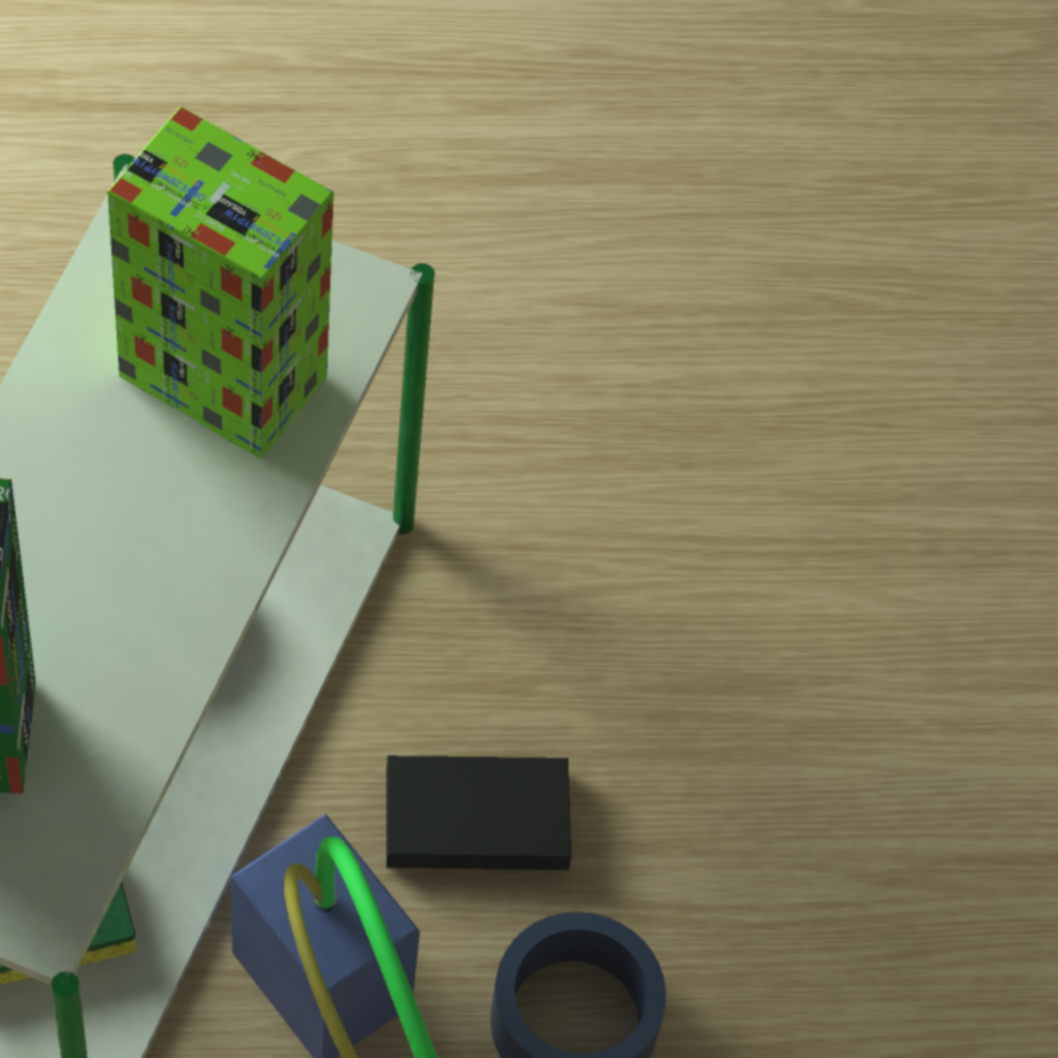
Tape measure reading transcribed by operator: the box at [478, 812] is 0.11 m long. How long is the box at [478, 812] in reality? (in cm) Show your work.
Physical size: about 11.0 cm (your figure)
There's nothing to calculate: the length is 11.0 cm.
